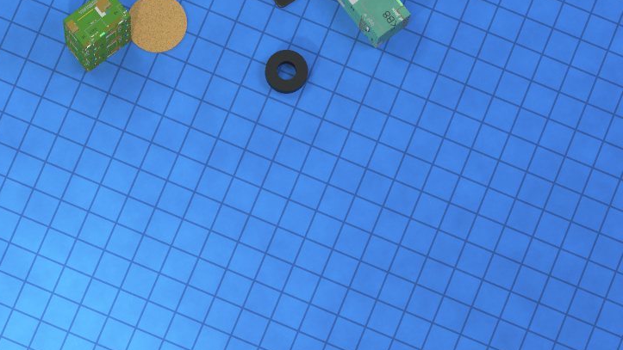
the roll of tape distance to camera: 5.26 m
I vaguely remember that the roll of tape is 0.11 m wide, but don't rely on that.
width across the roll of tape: 0.07 m
